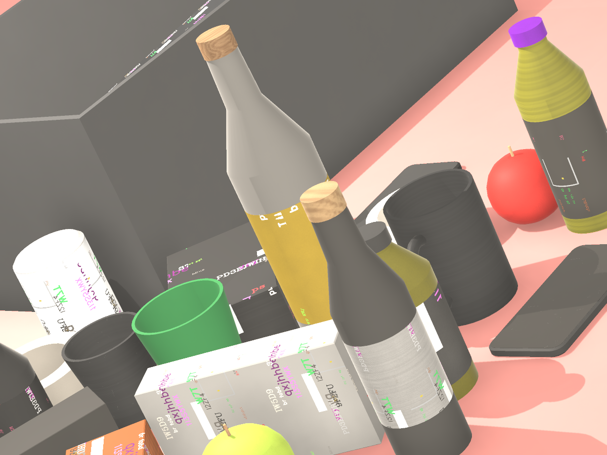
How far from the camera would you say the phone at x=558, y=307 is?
The z-distance from the camera to the phone at x=558, y=307 is 1.79 m.
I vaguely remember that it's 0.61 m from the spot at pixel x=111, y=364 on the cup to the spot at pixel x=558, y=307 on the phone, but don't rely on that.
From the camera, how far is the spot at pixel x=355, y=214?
The camera sees the spot at pixel x=355, y=214 at a depth of 2.14 m.
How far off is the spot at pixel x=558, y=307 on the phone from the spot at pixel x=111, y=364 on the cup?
The vector from the spot at pixel x=111, y=364 on the cup to the spot at pixel x=558, y=307 on the phone has a length of 0.38 m.
